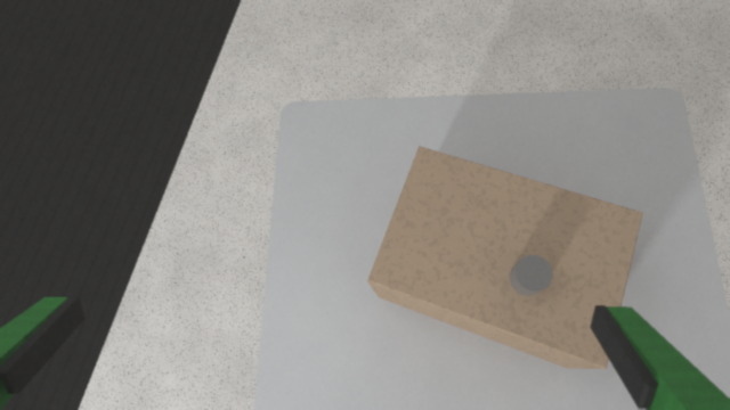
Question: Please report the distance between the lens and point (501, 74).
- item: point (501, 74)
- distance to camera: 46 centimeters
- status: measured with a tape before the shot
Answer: Measured from the camera, point (501, 74) is 46 centimeters away.

